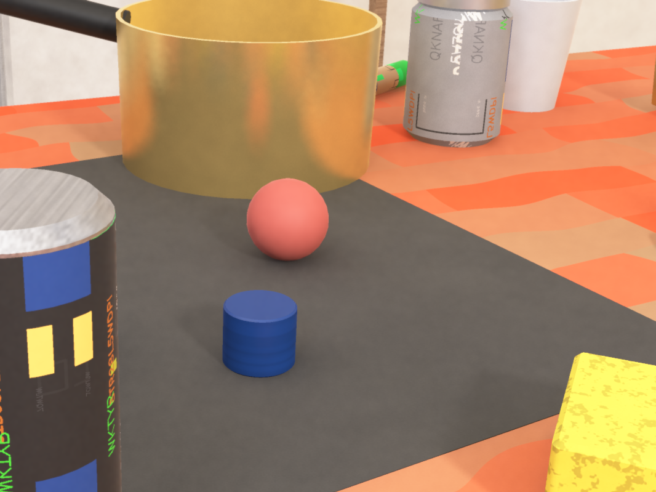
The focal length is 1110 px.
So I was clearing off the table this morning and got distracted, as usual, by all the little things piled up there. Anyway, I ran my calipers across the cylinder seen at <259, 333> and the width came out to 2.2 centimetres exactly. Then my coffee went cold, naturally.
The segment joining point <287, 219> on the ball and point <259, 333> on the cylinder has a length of 8.2 centimetres.
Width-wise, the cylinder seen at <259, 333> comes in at 2.2 centimetres.
